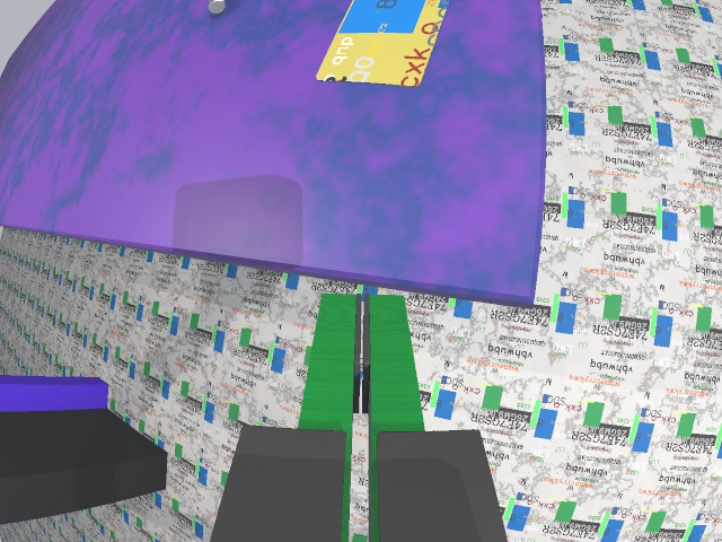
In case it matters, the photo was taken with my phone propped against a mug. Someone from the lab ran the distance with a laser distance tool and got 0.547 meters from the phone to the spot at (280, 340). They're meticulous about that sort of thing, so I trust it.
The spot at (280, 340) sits 0.547 meters from the camera.
